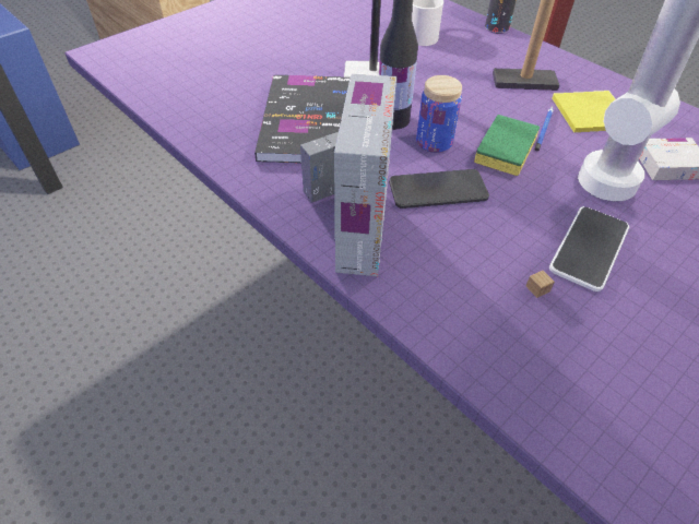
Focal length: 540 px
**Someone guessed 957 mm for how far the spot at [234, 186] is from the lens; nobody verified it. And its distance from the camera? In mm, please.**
839 mm.

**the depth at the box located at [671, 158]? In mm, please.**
854 mm.

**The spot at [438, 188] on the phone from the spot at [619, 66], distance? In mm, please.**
2146 mm.

